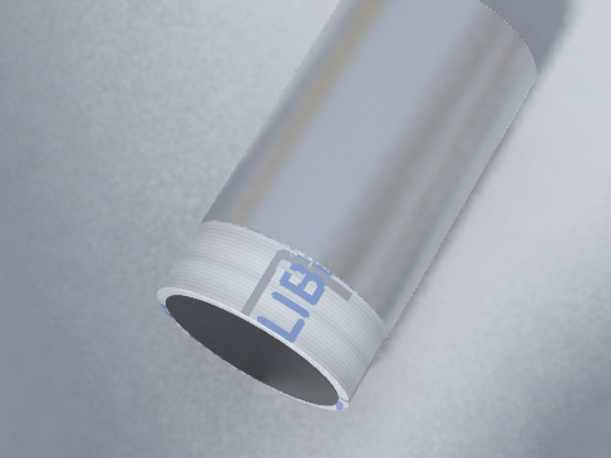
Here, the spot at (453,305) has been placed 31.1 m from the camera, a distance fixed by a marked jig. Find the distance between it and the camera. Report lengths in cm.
I think there's been a mix-up: it looks like 31.1 centimeters, not 31.1 m.
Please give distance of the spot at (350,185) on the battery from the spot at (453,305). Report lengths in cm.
around 3.8 centimeters
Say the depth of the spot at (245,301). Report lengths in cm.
around 27.7 centimeters
